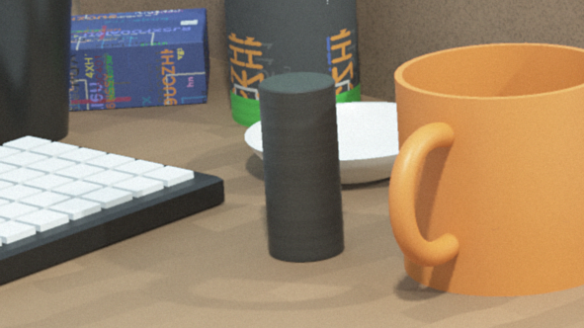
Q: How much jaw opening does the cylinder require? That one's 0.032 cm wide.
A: I think there's been a mix-up: it looks like 0.032 m, not 0.032 cm.
